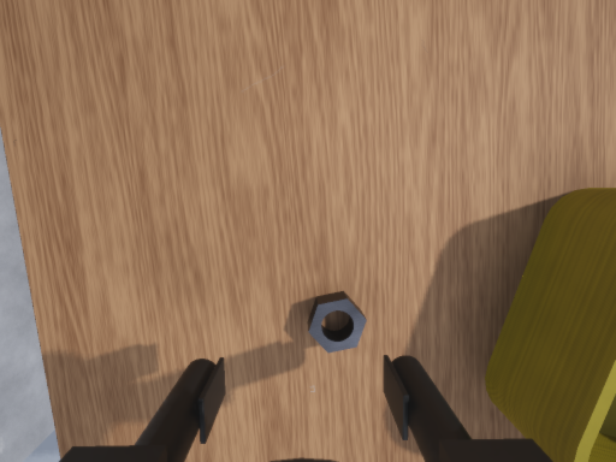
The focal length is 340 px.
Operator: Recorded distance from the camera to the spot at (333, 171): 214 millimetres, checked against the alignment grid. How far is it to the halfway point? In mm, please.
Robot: It works out to 107 millimetres.
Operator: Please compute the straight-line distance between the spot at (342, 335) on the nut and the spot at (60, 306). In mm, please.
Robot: The spot at (342, 335) on the nut and the spot at (60, 306) are 180 millimetres apart.
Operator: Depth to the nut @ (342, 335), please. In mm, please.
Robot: The nut @ (342, 335) is at a depth of 218 millimetres.
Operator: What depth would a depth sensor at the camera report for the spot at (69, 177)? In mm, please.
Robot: Measured from the camera, the spot at (69, 177) is 208 millimetres away.
